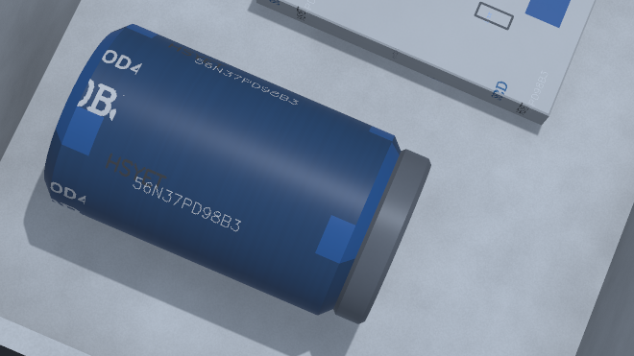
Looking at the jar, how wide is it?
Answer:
I'd estimate 8.4 cm.
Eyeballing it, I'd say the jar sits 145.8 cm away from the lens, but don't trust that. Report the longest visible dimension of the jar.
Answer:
15.1 cm.
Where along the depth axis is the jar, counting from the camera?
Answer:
Its depth is about 63 cm.
